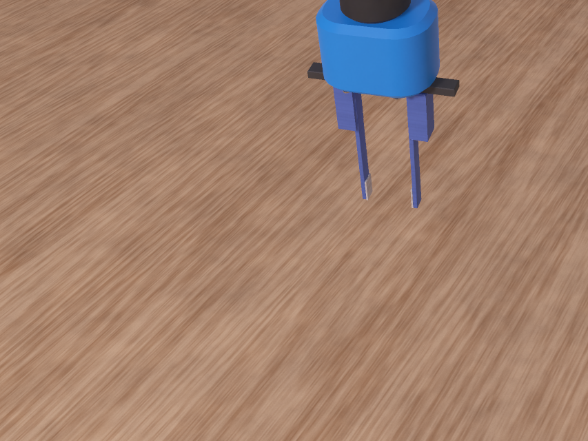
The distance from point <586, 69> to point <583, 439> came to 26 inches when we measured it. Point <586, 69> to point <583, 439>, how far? 26 inches.
